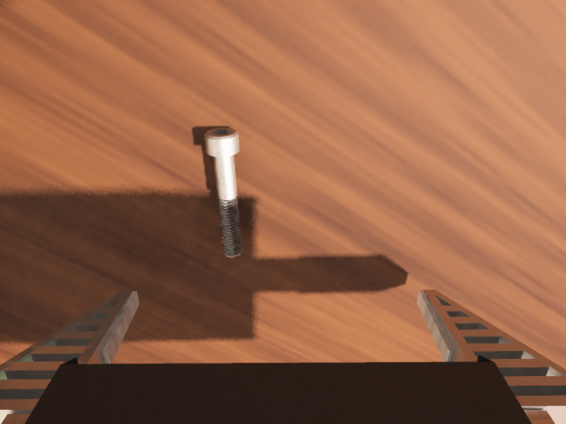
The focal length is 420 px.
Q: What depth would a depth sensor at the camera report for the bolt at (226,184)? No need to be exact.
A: 0.12 m.
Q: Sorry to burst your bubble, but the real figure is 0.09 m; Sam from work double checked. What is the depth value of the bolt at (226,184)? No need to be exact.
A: 0.09 m.
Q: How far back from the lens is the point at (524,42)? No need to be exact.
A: 0.08 m.
